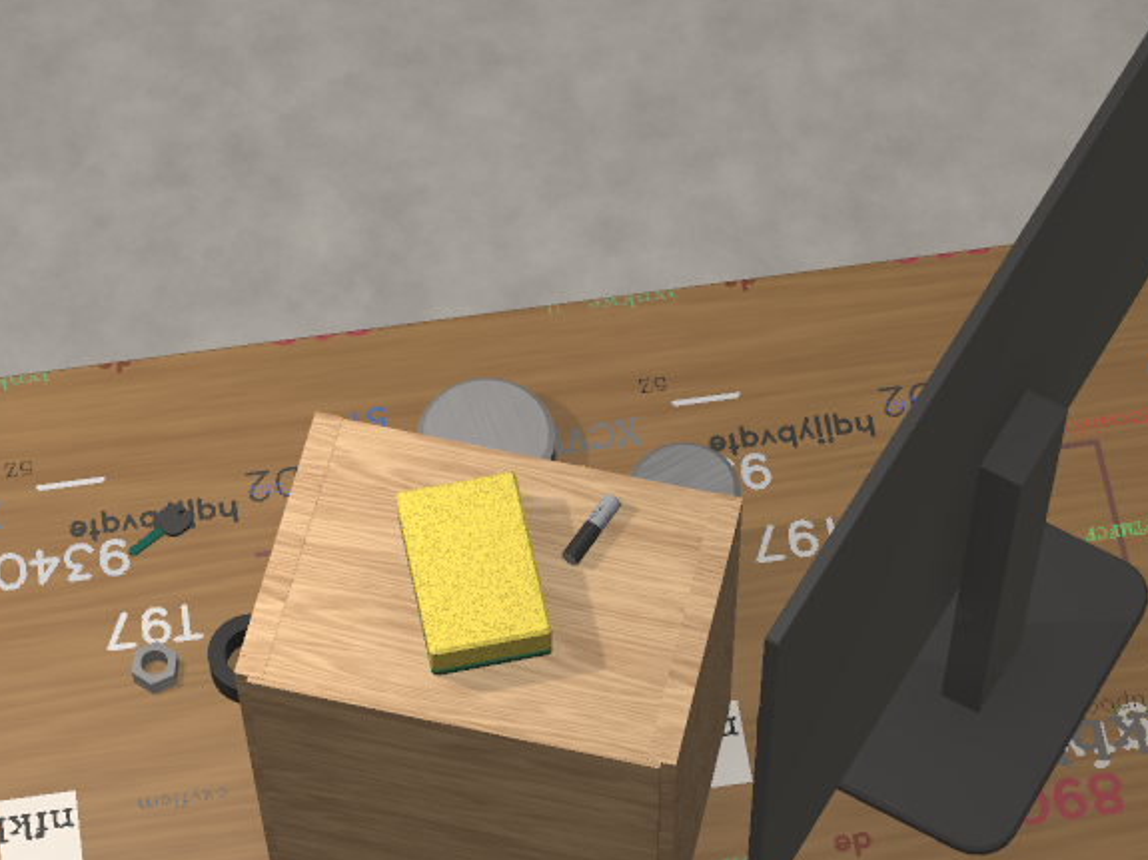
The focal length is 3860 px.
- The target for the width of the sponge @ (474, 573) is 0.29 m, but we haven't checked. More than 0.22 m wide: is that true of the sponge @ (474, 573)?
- No
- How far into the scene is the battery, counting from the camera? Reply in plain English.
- Roughly 2.07 m.
